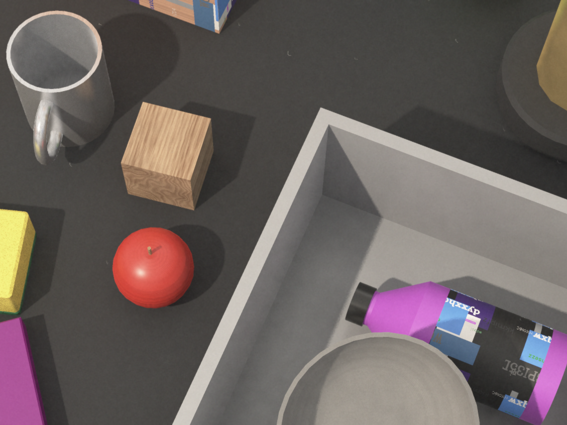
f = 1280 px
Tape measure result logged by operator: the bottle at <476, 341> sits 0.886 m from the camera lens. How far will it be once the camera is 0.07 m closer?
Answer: 0.816 m
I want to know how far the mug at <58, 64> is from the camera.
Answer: approx. 1.037 m
